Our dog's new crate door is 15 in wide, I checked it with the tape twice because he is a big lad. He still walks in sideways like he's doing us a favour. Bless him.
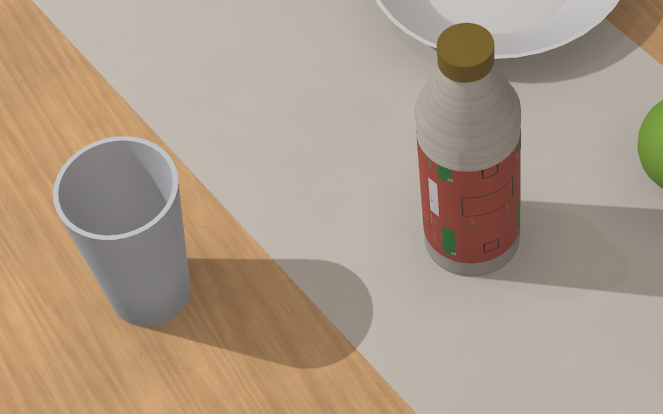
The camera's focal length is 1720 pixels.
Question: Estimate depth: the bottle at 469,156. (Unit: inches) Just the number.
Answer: 36.8

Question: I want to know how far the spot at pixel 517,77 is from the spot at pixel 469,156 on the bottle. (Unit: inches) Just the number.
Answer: 7.8

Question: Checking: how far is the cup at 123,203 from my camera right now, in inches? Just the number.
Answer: 40.1

